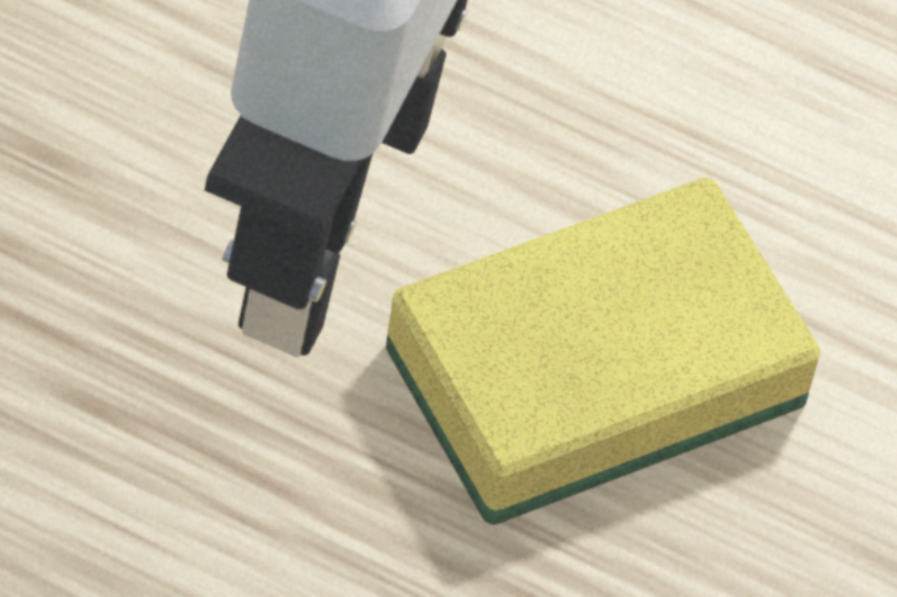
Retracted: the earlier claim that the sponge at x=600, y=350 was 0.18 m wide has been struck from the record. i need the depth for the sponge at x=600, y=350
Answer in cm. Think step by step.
Actual size ≈ 6.3 cm
Opposite edges: (557, 230), (647, 466)
Size in the image = √((647 - 557)² + (466 - 230)²) = 253 px
Focal length ≈ 5240 px
Depth = focal length · actual size / size in the image = 5240 · 6.3 / 253 = 130.5 cm
